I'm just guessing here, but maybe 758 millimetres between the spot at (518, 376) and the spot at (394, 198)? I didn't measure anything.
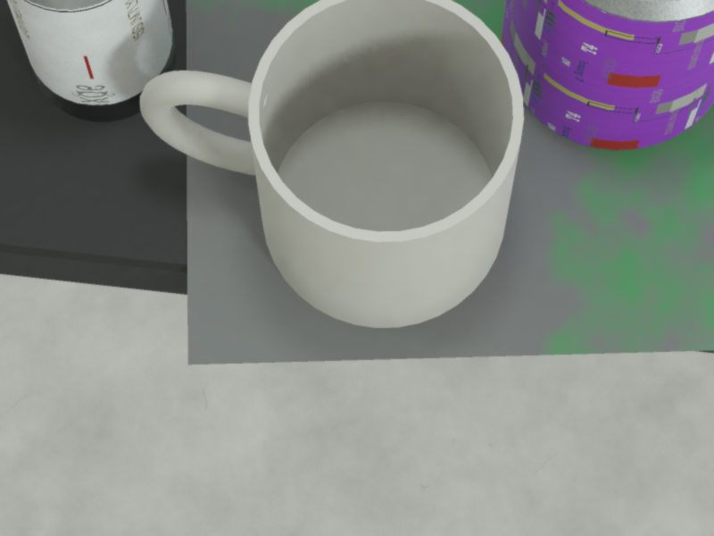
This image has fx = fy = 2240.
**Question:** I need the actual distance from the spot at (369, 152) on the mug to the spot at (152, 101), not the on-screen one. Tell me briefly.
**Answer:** Around 87 millimetres.

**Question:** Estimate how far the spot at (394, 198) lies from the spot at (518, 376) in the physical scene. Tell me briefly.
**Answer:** approx 853 millimetres

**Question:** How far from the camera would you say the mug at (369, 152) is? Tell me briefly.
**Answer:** Close to 714 millimetres.

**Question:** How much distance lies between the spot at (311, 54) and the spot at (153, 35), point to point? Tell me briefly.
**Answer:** The distance is about 54 millimetres.

